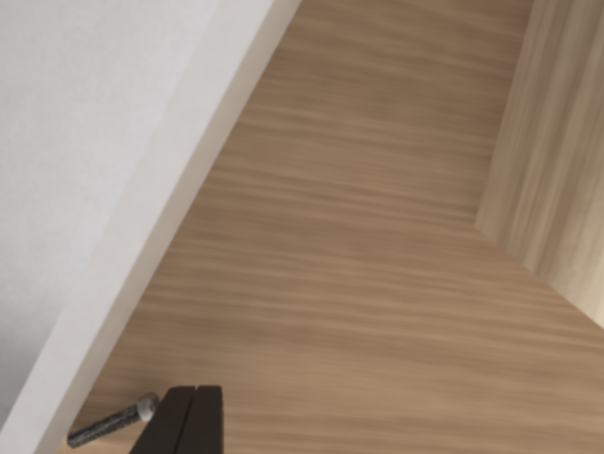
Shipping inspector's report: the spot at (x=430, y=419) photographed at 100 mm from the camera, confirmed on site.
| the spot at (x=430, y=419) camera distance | 100 mm |
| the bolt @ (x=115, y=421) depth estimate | 93 mm |
